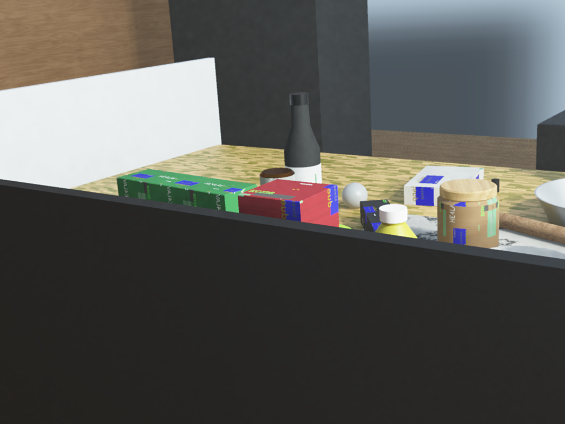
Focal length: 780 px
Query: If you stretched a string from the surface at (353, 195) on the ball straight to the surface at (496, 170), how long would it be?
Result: Looks like 16.1 inches.
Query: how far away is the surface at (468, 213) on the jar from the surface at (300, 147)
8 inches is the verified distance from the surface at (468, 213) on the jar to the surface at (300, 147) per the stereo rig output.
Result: From what you told me, 8 inches.
